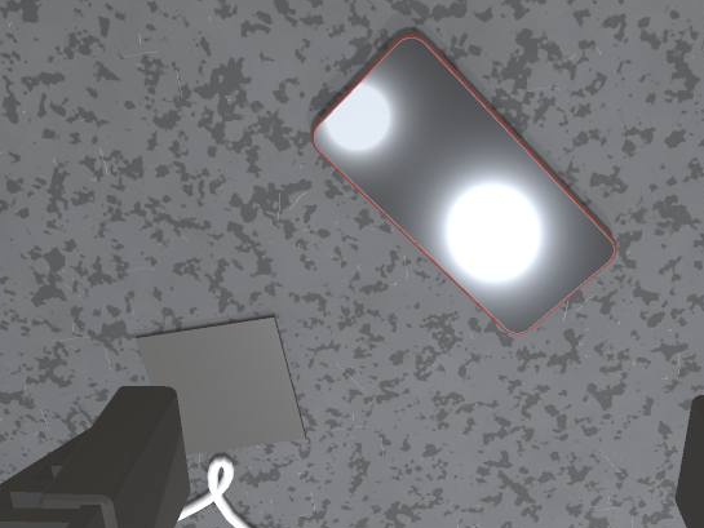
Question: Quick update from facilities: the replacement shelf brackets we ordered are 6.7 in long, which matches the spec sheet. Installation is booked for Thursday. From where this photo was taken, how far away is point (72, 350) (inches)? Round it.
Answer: About 17 in.

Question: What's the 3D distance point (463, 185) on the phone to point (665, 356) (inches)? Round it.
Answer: About 6 in.

